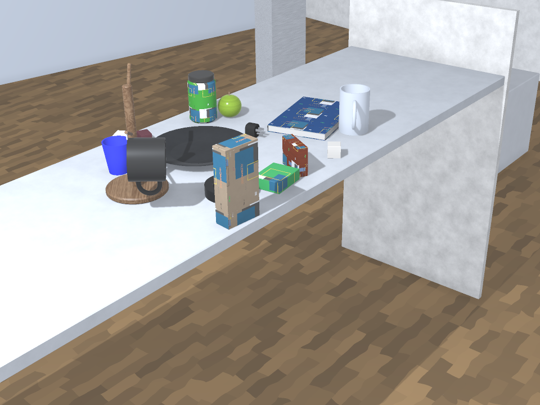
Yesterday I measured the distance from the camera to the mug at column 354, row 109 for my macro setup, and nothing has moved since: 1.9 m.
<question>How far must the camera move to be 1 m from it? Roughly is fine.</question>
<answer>0.9 m</answer>
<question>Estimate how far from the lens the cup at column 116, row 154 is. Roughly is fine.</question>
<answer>~1.7 m</answer>
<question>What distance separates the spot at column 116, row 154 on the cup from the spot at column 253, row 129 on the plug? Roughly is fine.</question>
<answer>~0.4 m</answer>
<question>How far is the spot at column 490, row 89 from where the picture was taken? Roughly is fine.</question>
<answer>~2.3 m</answer>
